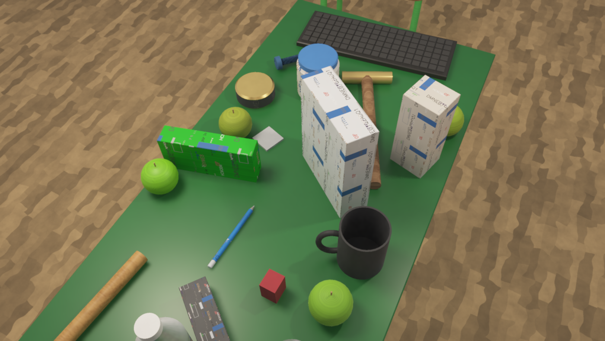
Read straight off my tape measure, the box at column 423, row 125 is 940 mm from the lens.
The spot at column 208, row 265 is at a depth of 933 mm.
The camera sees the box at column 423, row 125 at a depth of 940 mm.
